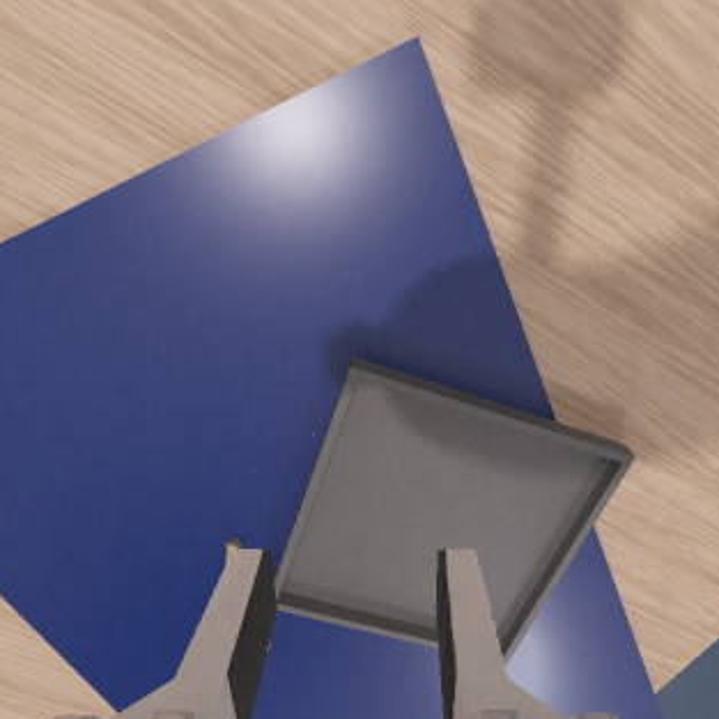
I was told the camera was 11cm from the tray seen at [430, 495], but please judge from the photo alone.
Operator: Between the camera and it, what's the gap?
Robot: 32cm
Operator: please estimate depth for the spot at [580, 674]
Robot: 37cm
